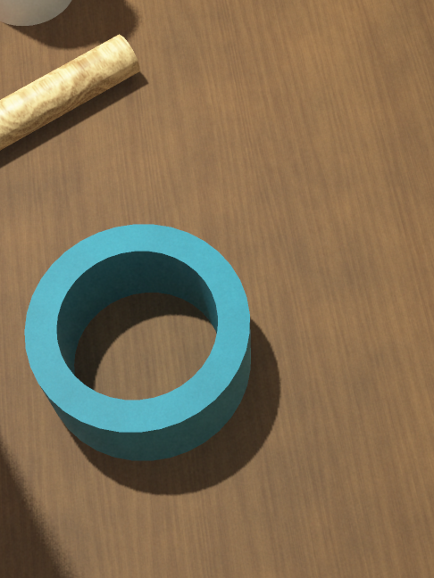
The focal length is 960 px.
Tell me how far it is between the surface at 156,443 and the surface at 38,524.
7 centimeters
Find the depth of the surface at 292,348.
49 centimeters
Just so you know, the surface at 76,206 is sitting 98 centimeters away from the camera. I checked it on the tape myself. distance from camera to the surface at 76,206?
98 centimeters
